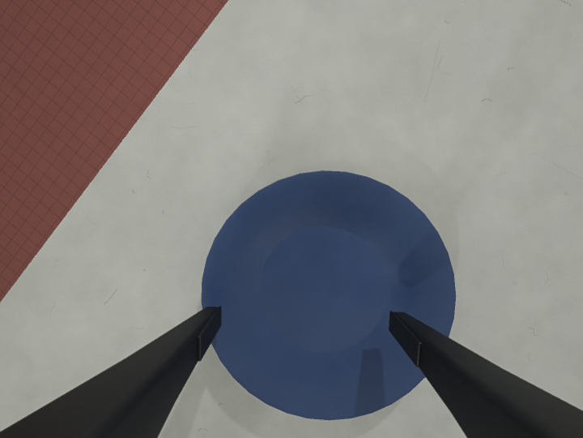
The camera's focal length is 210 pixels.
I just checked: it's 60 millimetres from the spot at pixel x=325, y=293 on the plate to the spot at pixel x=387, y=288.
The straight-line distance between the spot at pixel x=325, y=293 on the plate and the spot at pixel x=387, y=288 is 60 millimetres.
